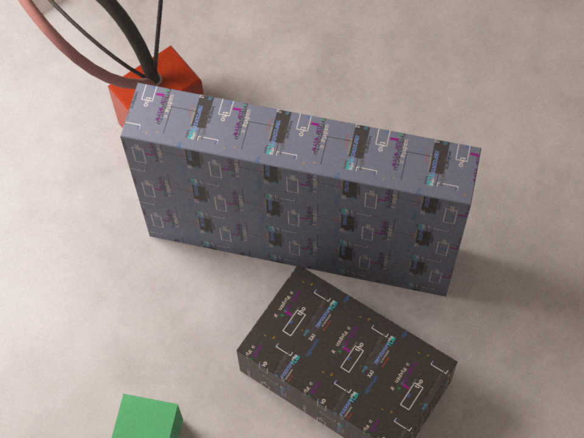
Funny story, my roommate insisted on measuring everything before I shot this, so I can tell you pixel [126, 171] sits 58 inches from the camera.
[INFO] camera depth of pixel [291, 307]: 51.9 inches
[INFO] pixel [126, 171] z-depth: 58 inches
